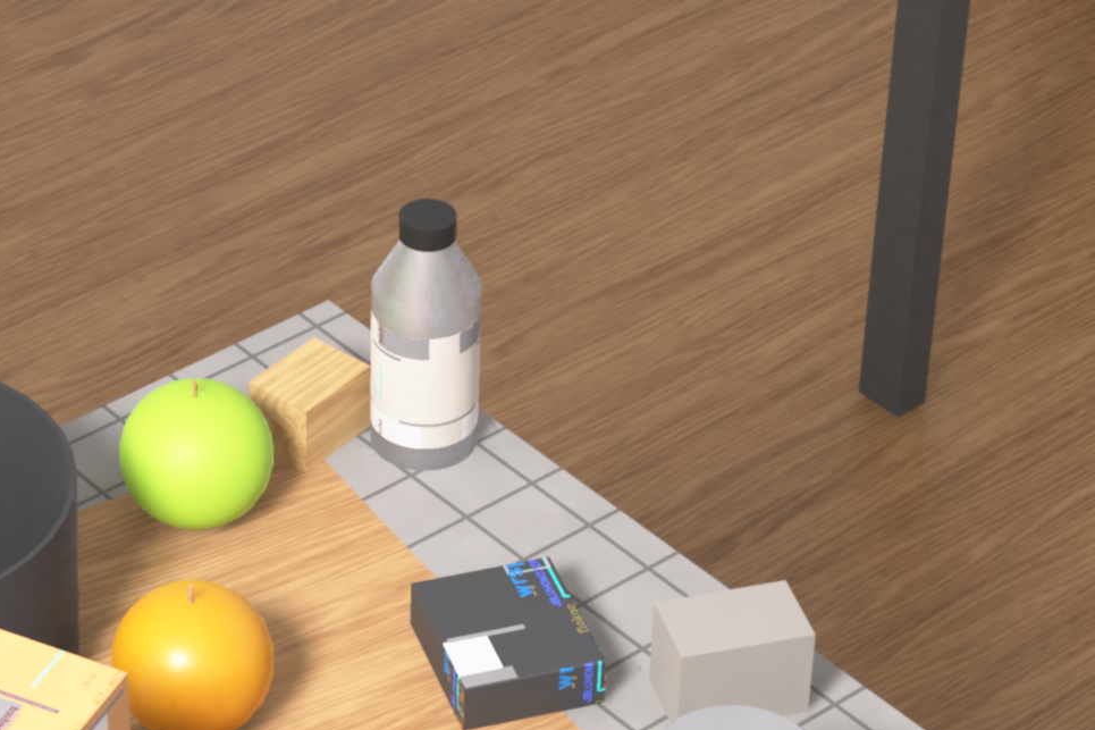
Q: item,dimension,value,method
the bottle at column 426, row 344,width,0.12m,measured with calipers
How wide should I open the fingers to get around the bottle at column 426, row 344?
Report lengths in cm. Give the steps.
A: True size ≈ 12.0 cm, as given
No estimate is needed, so the answer is 12.0 cm.
